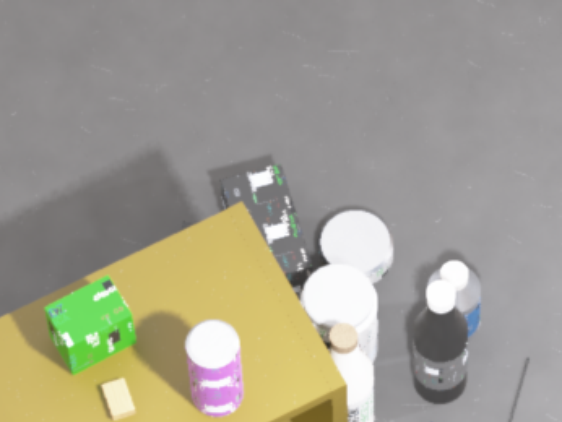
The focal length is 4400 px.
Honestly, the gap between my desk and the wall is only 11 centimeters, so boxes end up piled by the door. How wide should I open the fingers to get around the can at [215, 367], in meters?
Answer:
0.05
